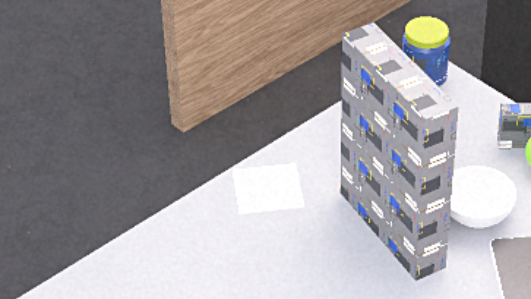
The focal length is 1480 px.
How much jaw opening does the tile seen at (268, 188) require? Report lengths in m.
0.1 m
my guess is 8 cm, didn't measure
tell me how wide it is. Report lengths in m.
0.1 m
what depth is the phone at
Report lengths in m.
2.13 m
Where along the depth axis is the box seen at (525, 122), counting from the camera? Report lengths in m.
2.32 m
